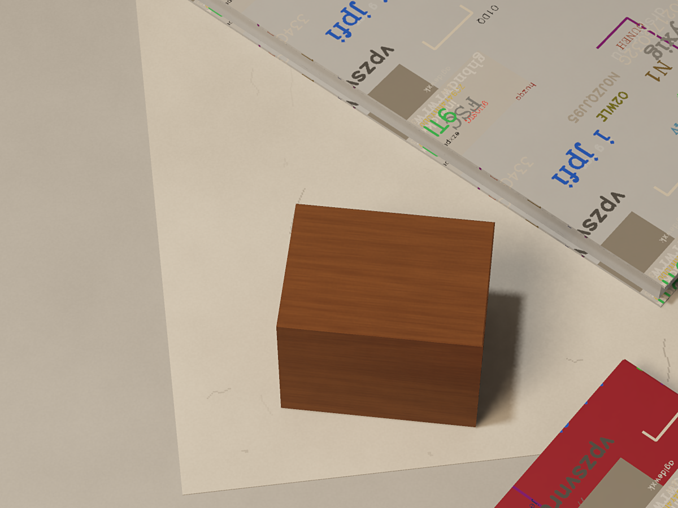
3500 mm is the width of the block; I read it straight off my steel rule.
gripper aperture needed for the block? It looks closer to 57 mm, so I'd double-check that 3500 mm.
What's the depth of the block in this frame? 600 mm.
